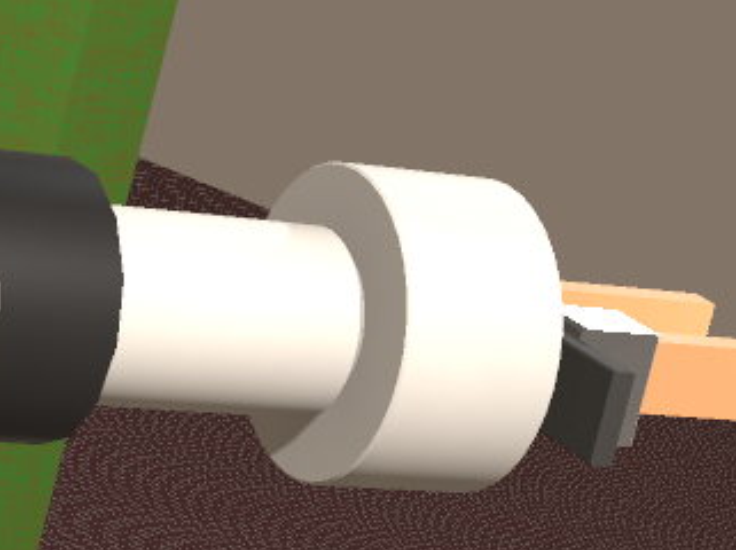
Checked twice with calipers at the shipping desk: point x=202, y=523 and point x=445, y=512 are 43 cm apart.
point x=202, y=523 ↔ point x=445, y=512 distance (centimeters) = 43
